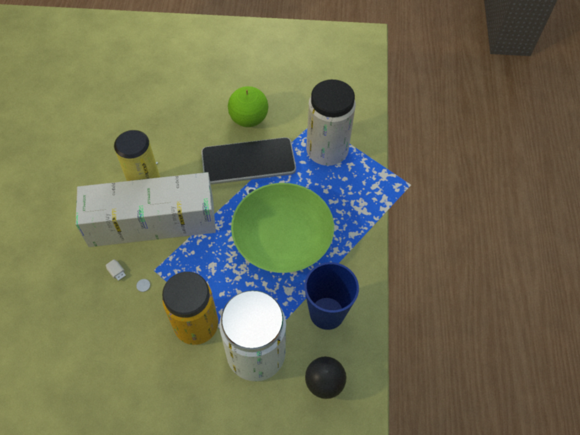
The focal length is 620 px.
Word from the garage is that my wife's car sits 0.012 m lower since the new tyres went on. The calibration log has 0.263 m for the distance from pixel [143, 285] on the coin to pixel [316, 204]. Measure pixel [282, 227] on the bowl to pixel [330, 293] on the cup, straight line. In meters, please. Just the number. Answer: 0.122
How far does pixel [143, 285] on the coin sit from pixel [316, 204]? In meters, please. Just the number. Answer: 0.263
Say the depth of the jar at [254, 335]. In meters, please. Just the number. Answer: 0.676
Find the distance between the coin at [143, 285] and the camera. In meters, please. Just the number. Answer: 0.833
